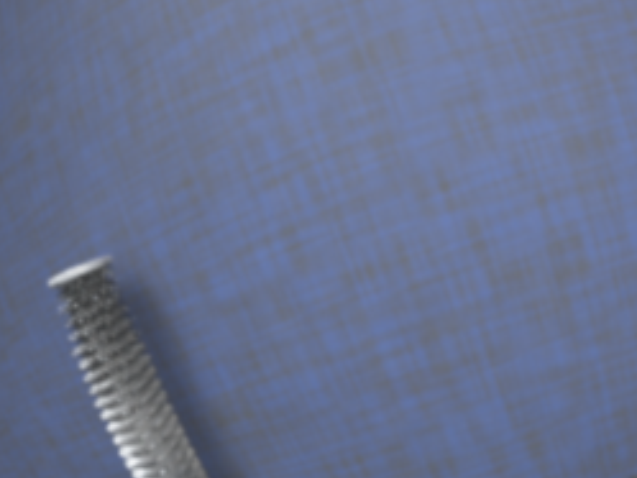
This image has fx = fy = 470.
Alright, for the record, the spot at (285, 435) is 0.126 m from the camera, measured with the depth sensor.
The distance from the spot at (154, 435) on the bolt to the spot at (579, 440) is 0.116 m.
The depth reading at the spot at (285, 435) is 0.126 m.
